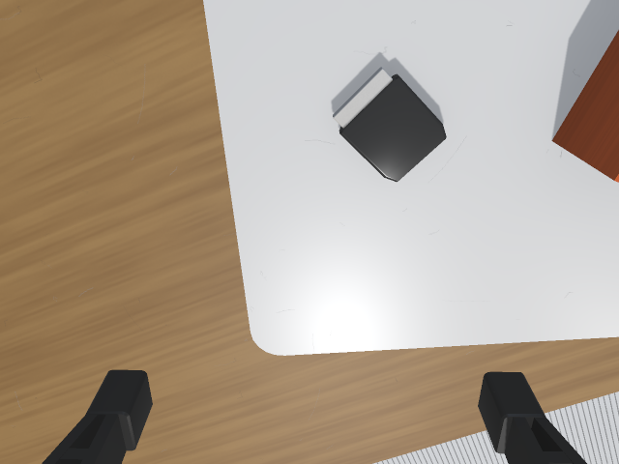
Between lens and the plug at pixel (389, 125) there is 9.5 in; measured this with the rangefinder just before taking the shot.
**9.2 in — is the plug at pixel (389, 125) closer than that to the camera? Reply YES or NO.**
NO

